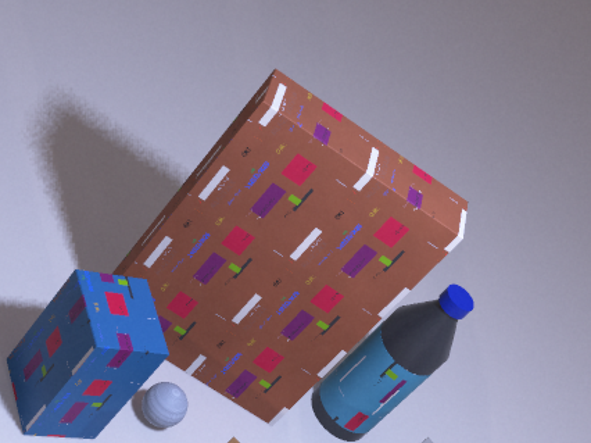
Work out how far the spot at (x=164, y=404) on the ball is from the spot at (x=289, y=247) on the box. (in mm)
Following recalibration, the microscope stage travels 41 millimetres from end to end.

171

